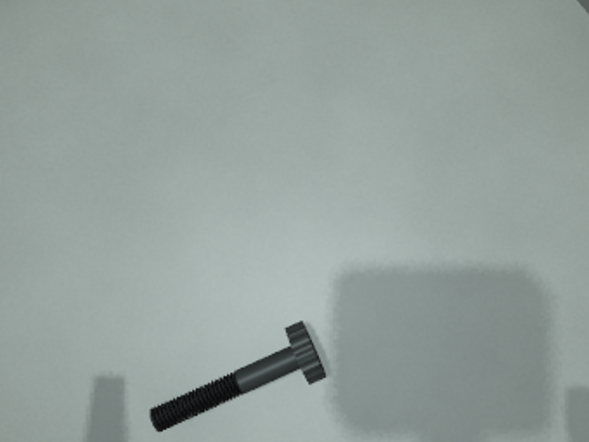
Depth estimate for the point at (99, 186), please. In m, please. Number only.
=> 0.164
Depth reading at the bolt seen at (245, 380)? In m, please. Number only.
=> 0.143
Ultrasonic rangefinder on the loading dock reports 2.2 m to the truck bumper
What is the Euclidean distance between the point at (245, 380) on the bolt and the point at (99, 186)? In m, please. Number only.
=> 0.063
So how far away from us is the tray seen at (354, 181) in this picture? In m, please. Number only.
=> 0.16
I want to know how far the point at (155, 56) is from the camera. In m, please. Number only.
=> 0.169
